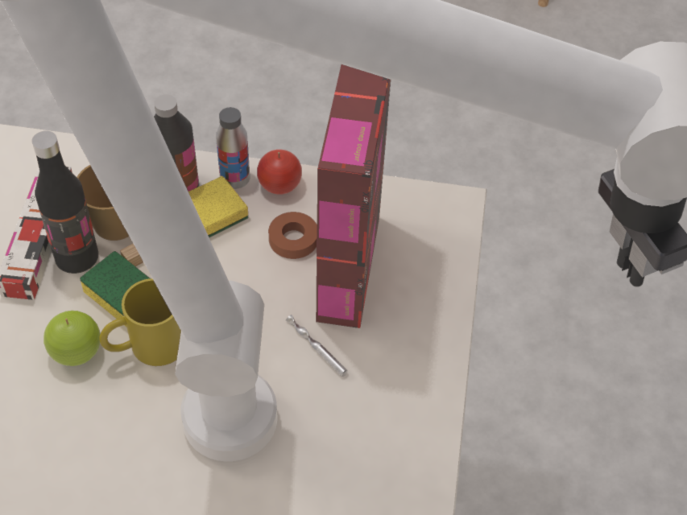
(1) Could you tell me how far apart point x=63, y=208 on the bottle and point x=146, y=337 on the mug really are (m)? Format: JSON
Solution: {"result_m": 0.2}
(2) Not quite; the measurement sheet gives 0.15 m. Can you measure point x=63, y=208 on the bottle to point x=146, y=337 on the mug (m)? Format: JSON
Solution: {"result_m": 0.15}
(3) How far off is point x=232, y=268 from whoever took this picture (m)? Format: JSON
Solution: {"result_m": 1.13}
